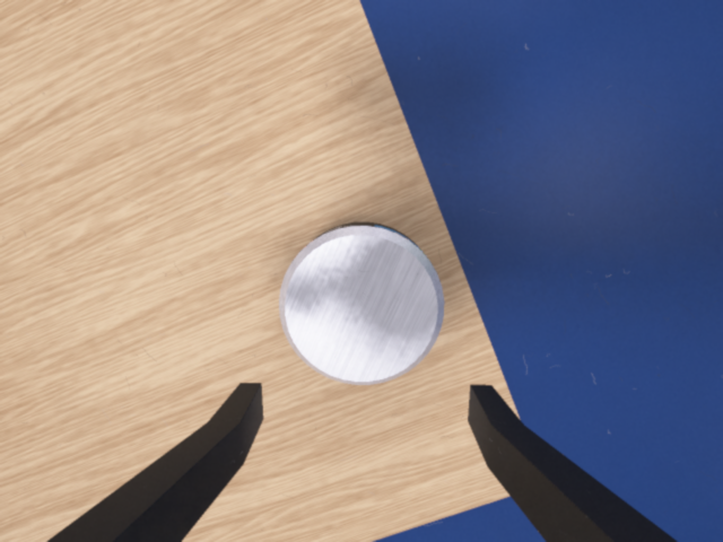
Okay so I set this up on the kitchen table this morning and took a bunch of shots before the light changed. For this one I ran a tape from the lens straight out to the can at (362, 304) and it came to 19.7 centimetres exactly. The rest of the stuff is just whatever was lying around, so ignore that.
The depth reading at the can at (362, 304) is 19.7 centimetres.
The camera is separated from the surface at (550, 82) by 20.7 centimetres.
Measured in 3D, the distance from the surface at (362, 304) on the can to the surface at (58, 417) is 22.1 centimetres.
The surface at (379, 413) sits 24.7 centimetres from the camera.
